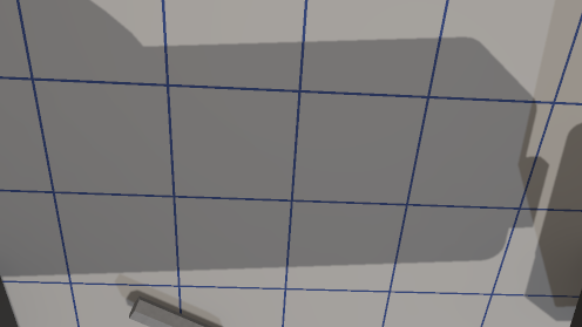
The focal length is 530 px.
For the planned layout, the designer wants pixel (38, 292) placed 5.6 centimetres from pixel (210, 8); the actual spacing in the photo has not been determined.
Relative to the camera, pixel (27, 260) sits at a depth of 9.6 centimetres.
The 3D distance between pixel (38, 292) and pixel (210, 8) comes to 6.4 centimetres.
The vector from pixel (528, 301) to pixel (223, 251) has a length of 6.1 centimetres.
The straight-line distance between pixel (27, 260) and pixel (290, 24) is 6.4 centimetres.
